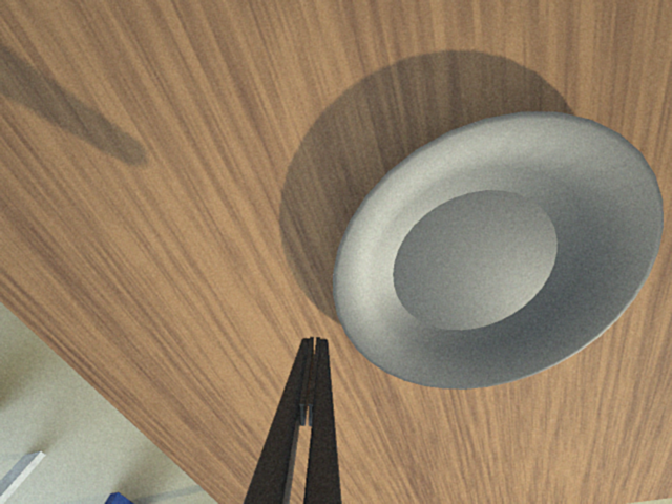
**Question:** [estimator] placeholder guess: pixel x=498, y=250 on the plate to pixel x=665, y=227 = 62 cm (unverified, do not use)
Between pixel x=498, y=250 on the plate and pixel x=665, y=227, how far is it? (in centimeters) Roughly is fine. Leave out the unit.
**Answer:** 11

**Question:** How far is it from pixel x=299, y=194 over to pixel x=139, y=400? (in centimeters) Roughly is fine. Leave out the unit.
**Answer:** 26

